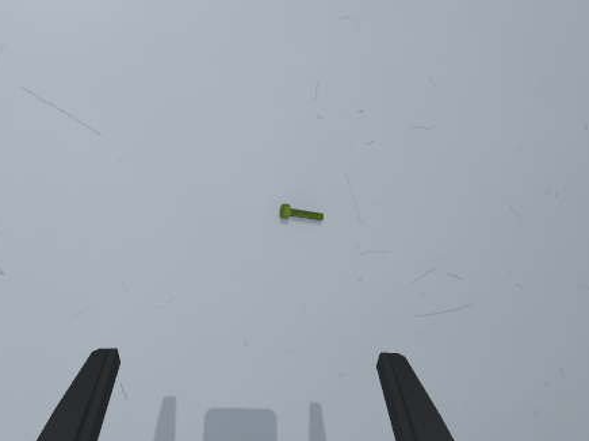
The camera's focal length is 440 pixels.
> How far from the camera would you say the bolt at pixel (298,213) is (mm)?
217
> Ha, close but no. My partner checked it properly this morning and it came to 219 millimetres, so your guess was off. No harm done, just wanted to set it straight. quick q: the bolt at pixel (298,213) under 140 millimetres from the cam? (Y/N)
N
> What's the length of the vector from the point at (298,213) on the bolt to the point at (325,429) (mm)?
127
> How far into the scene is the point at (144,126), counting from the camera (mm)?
191
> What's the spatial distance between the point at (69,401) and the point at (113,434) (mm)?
145
